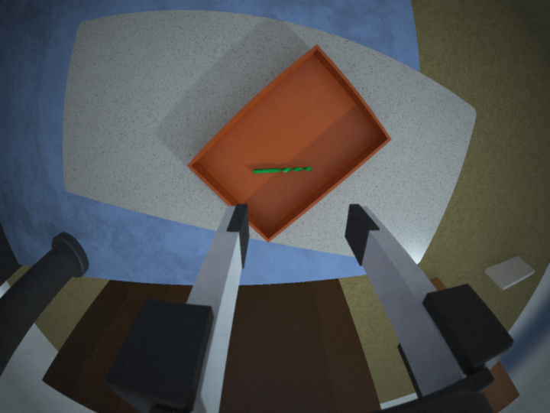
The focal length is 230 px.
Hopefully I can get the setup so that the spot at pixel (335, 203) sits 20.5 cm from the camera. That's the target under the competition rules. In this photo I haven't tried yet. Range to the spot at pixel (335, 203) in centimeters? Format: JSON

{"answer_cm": 27.6}

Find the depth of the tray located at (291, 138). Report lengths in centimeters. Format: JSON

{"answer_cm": 24.2}

